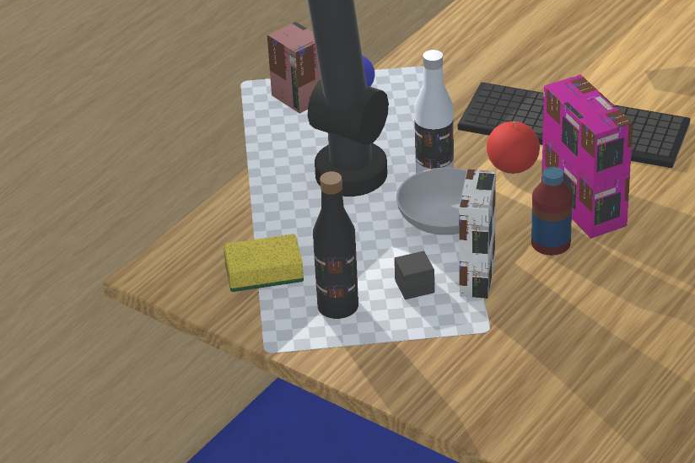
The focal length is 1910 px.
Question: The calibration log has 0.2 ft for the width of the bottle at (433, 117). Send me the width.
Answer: 0.2 ft

